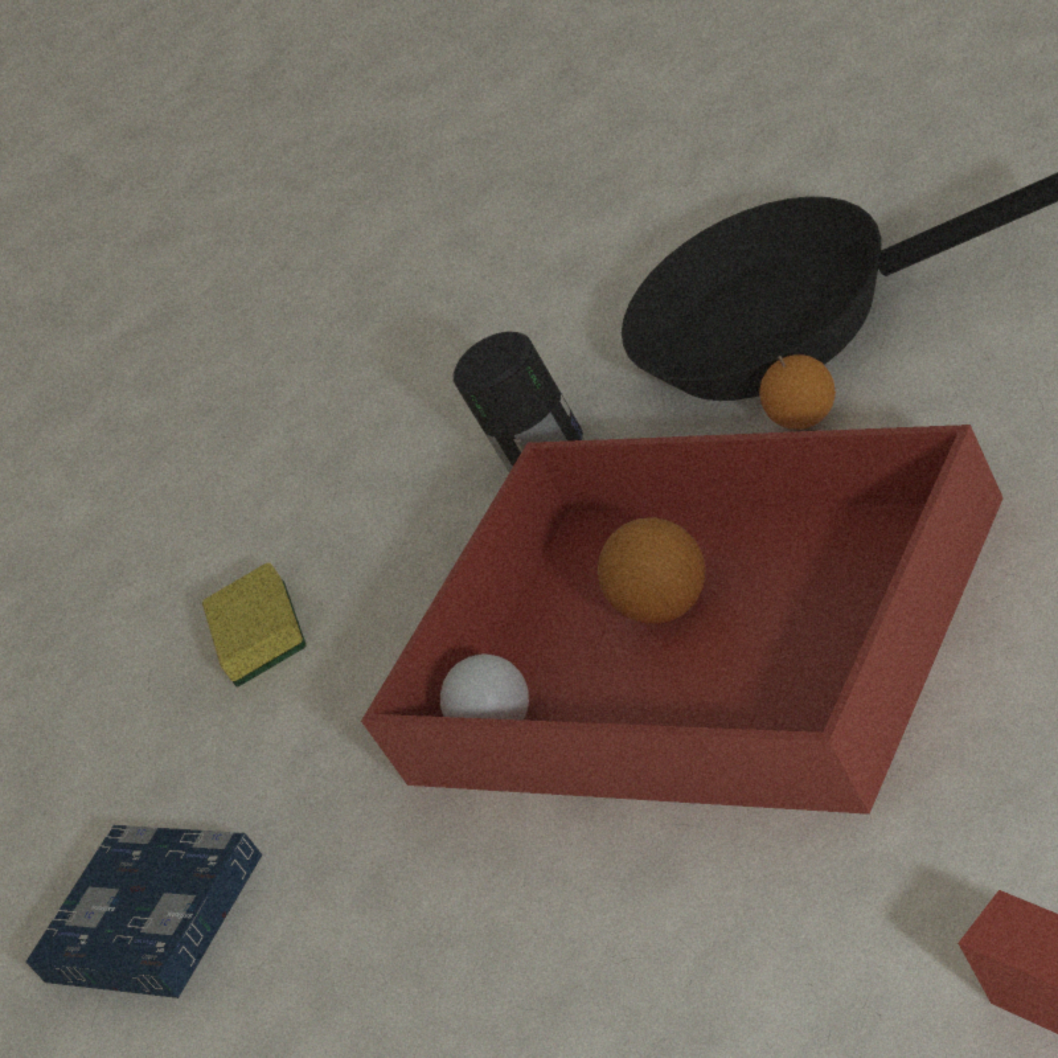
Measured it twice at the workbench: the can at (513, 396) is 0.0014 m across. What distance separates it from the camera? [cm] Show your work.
0.0014 m can't be right, so I'll go by the picture.
Physical span ~ 7.2 cm
Endpoints: (477, 421), (551, 377)
Span in pixels = sqrt((551 - 477)**2 + (421 - 377)**2) = 86 px
Focal length ~ 2390 px
Distance = focal length * physical span / span in pixels = 2390 * 7.2 / 86 = 200.1 cm
